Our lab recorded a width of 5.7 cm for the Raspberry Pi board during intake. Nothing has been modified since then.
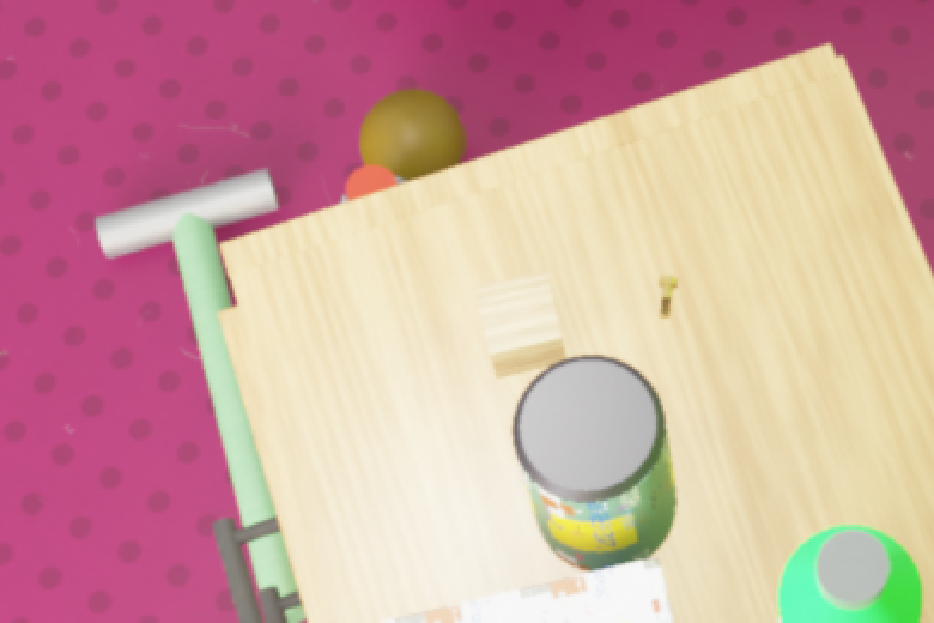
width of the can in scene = 6.3 cm
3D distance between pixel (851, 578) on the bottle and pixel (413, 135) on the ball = 68.9 cm
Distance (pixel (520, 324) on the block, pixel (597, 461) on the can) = 13.5 cm
